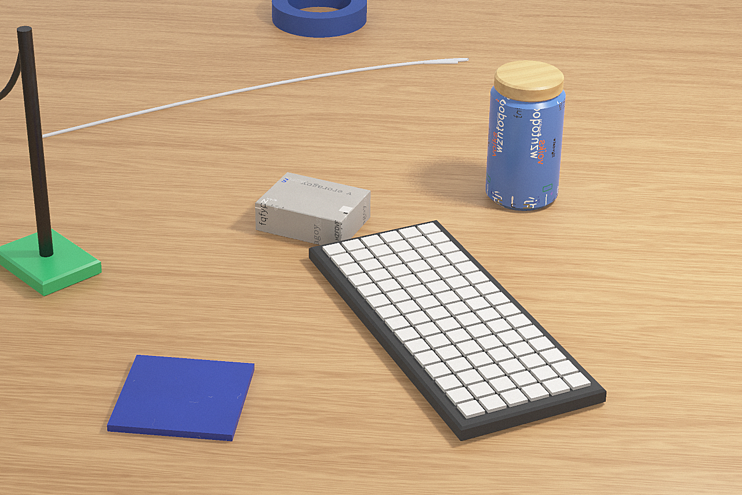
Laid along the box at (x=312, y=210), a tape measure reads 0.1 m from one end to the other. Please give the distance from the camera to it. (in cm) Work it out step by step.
Physical span = 10.0 cm (from the question)
Endpoints: (259, 198), (365, 222)
Span in the image = sqrt((365 - 259)^2 + (222 - 198)^2) = 109 px
Focal length ≈ 1690 px
Distance = focal length * physical span / span in the image = 1690 * 10.0 / 109 = 155.0 cm
